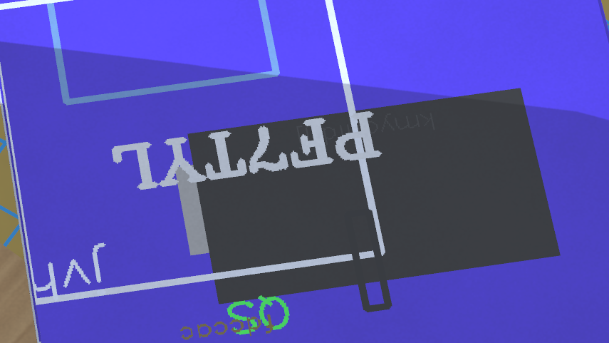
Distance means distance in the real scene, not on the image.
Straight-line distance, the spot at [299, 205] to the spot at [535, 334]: 60 mm.
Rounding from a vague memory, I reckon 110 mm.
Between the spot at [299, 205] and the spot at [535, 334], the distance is 60 mm.
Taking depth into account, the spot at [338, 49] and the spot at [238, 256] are 58 mm apart.
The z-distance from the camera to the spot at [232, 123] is 810 mm.
